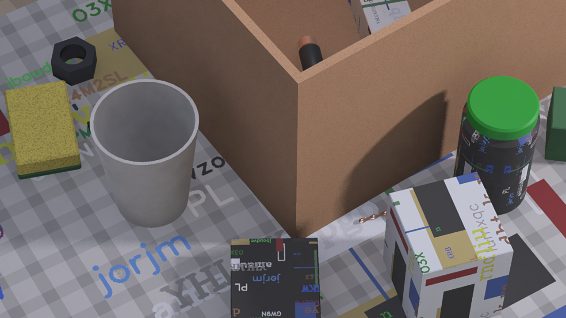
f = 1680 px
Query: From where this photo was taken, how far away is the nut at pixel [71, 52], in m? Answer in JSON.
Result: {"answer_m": 1.59}
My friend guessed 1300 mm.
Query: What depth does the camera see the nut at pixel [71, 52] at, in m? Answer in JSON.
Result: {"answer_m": 1.59}
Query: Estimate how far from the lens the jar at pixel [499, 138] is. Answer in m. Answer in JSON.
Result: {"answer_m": 1.39}
